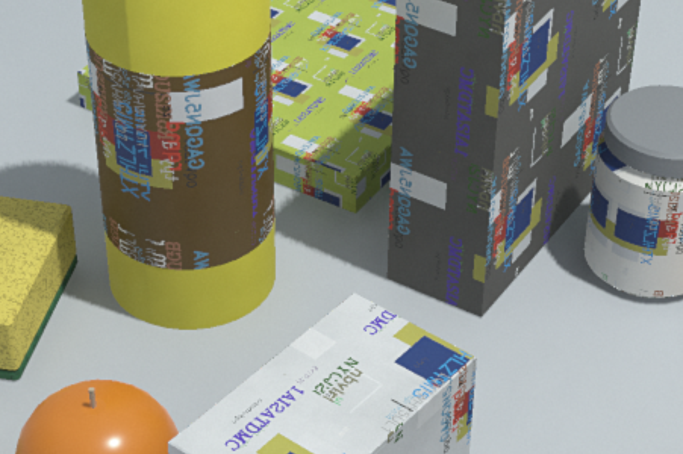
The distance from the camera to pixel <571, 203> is 968 mm.
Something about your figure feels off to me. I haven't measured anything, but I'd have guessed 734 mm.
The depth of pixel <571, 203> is 968 mm.
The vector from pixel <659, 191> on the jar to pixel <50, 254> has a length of 309 mm.
